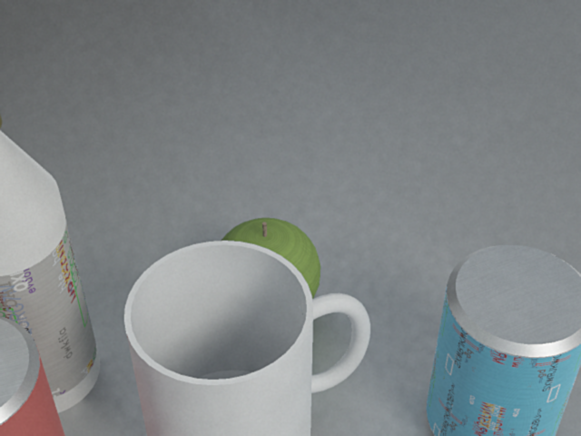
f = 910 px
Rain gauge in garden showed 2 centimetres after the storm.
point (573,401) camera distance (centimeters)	54
